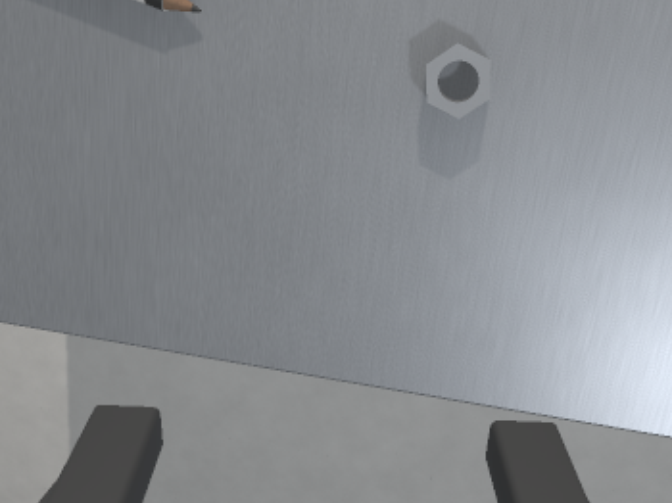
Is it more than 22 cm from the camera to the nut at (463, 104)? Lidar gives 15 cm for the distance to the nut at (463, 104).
no
